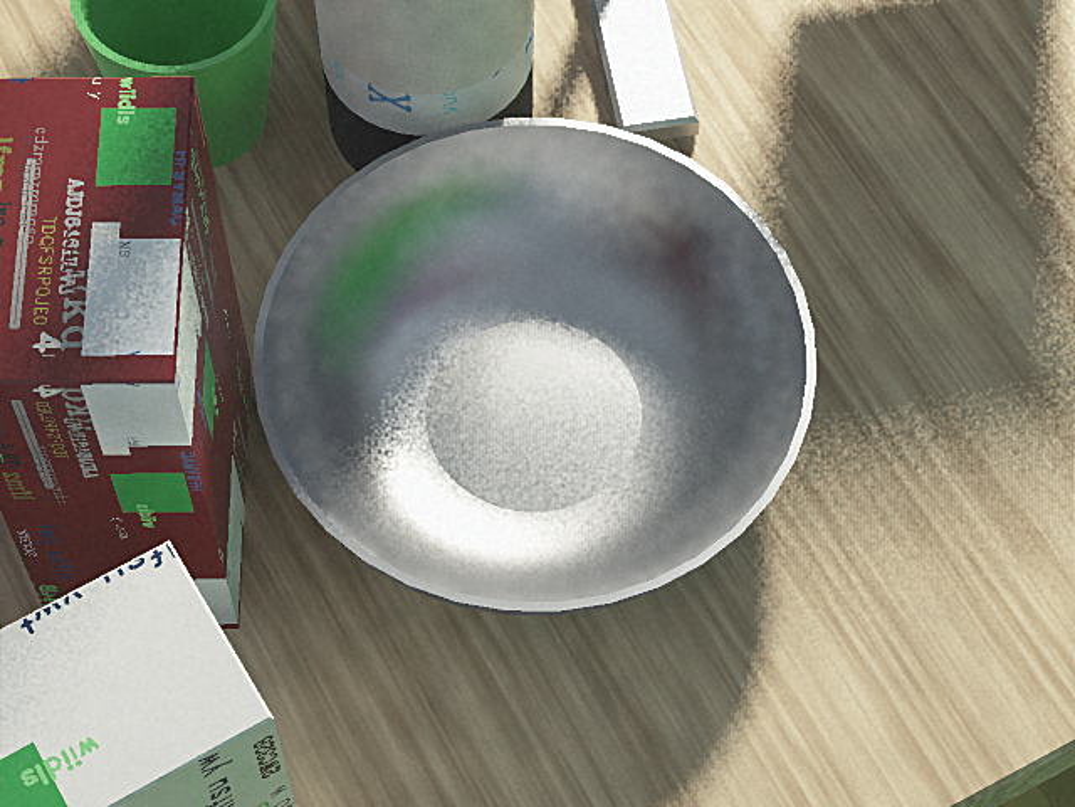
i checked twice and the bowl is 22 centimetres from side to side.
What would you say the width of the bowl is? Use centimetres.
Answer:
22
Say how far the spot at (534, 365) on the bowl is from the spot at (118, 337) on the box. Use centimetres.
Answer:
26.4
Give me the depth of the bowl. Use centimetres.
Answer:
100.1
